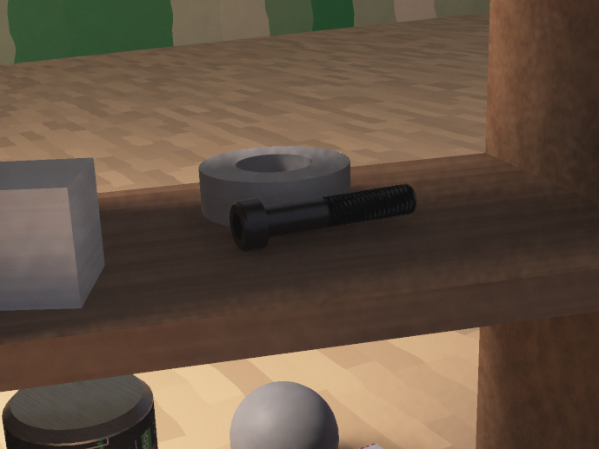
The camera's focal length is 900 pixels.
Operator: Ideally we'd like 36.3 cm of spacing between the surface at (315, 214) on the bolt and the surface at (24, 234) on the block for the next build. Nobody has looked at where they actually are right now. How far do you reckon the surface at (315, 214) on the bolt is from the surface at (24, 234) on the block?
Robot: 10.8 cm
